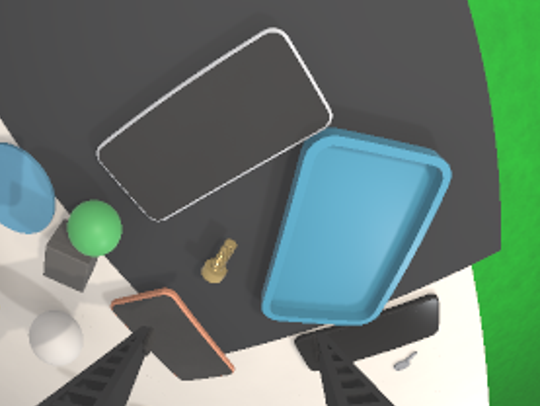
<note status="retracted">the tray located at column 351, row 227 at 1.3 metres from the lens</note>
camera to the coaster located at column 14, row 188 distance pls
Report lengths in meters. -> 0.241 metres
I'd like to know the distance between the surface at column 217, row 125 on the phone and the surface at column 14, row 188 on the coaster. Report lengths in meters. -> 0.185 metres
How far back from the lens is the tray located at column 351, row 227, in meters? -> 0.276 metres
